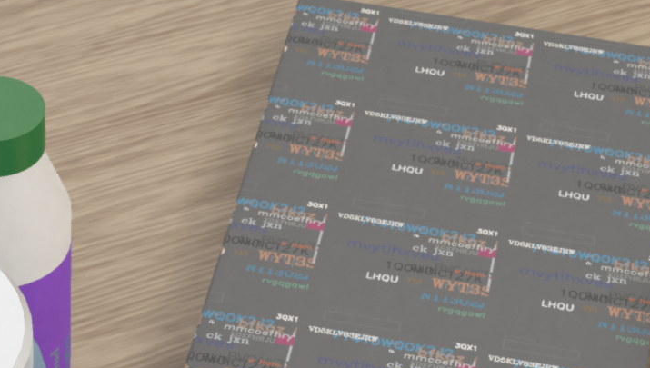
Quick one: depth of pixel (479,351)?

31.9 inches

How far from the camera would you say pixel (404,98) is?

35.8 inches

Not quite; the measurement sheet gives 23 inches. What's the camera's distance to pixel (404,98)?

23 inches

